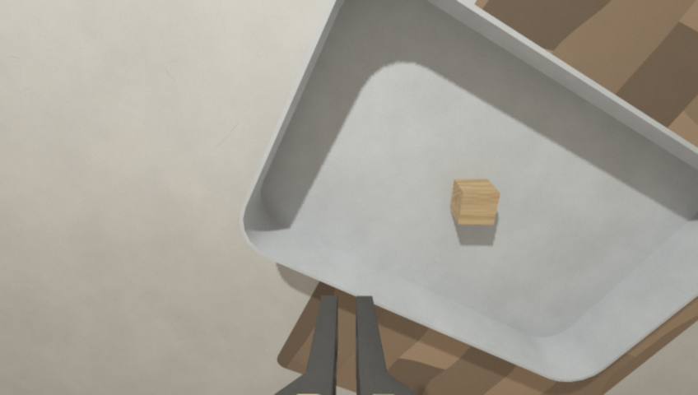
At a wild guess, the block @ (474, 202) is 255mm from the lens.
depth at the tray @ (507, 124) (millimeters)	197
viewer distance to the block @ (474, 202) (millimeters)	195
